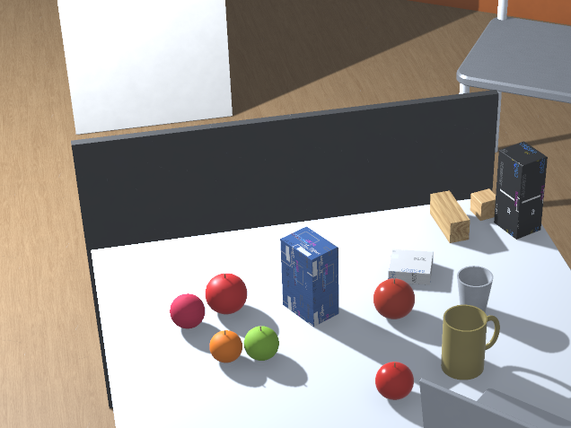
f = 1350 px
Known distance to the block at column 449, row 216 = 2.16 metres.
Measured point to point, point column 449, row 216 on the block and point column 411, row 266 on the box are 0.13 metres apart.
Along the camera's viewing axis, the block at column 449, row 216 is 2.16 metres out.
